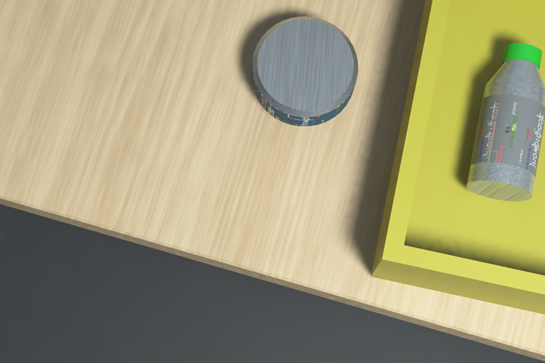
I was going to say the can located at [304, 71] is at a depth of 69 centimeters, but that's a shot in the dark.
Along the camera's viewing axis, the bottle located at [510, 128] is 92.5 centimeters out.
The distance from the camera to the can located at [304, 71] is 95.2 centimeters.
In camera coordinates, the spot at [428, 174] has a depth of 96.7 centimeters.
